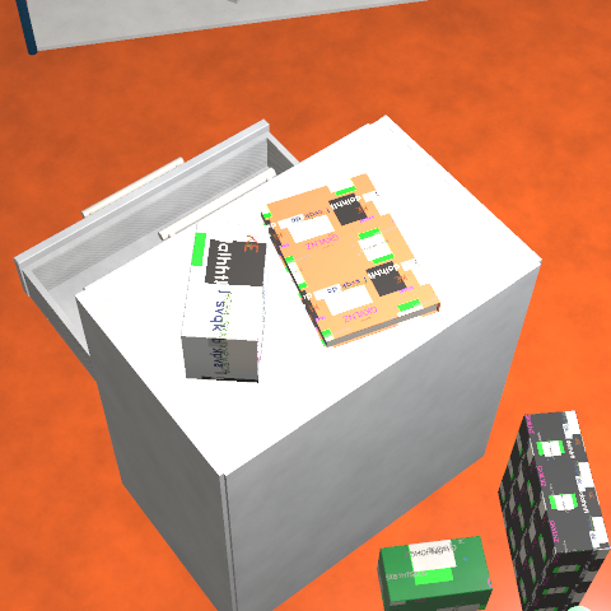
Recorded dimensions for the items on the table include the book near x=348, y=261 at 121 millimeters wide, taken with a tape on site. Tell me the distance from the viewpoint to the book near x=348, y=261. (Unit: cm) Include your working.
Real span = 12.1 cm, as given
Edge pixels: (294, 286), (400, 233)
Apparent span = sqrt((400 - 294)^2 + (286 - 233)^2) = 119 px
Focal length ≈ 1210 px
Depth = focal length * real span / apparent span = 1210 * 12.1 / 119 = 123.0 cm
